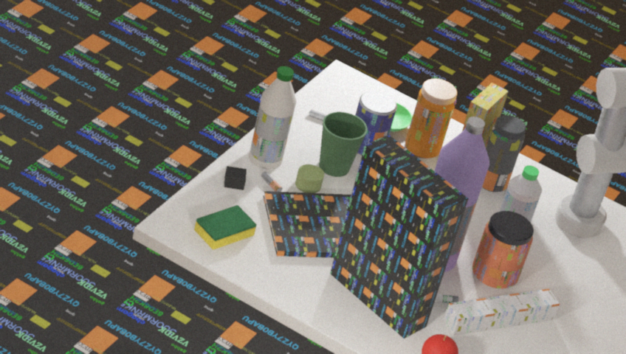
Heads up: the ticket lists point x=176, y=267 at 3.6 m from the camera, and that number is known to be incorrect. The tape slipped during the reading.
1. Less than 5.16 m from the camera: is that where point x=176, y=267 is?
yes
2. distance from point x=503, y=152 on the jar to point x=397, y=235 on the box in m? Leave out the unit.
0.46
